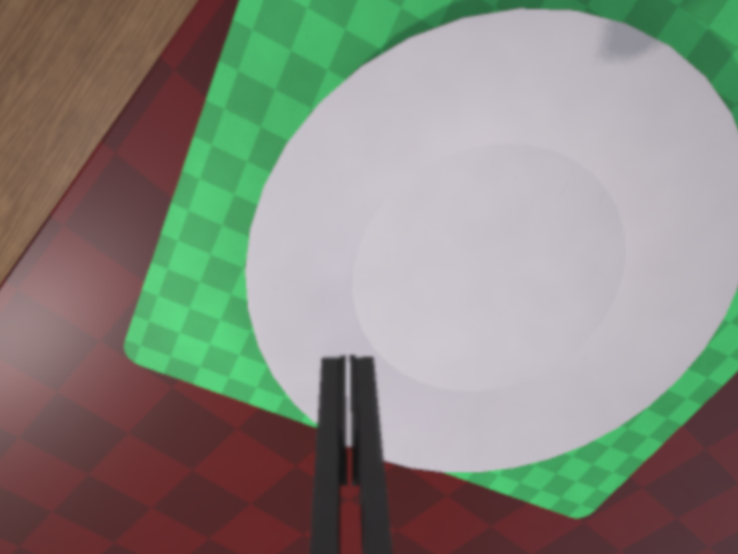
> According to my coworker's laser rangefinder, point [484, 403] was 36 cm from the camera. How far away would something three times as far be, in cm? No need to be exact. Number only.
108
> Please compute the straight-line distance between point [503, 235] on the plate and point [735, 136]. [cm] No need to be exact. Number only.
13
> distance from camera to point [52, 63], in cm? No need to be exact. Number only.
130
